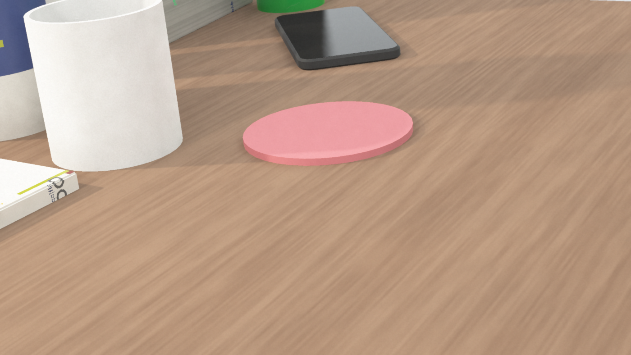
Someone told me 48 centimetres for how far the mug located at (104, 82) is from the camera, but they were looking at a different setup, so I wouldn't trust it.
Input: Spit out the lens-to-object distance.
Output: Approx. 54.8 centimetres.
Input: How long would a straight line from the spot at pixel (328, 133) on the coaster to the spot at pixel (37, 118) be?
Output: Approx. 19 centimetres.
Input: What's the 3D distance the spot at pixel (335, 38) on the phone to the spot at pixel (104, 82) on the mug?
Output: Approx. 25.2 centimetres.
